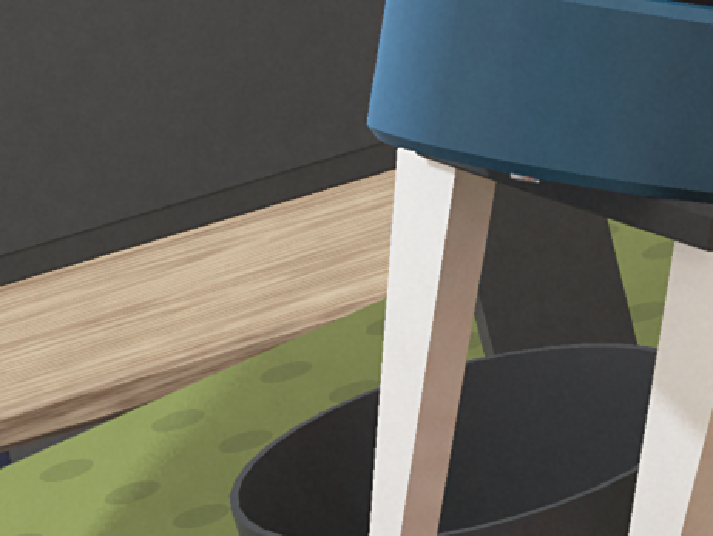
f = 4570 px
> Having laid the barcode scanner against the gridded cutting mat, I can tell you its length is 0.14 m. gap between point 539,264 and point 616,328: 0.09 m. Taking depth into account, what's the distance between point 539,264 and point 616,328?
0.09 m
